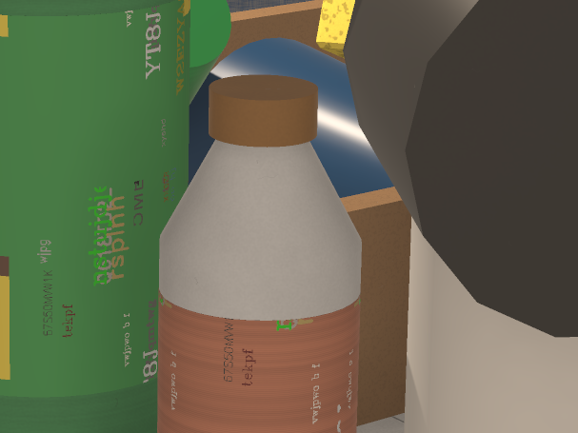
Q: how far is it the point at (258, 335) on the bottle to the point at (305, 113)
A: About 6.1 centimetres
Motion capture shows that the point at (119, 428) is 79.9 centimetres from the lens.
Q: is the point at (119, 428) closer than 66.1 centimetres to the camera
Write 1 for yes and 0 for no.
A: 0
